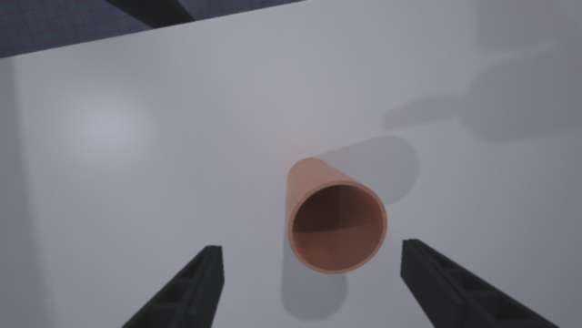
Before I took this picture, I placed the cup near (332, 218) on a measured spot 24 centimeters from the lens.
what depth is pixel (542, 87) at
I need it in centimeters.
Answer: 28
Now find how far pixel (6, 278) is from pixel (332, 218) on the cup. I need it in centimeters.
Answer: 29
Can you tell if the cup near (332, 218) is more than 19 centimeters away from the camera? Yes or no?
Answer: Yes.
